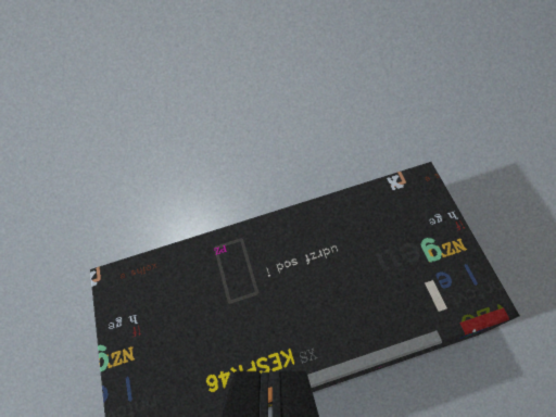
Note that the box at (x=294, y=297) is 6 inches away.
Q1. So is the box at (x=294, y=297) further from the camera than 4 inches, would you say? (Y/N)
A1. Y

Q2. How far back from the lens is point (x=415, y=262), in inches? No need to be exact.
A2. 6 inches.

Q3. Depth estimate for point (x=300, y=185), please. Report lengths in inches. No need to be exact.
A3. 9 inches from the camera.

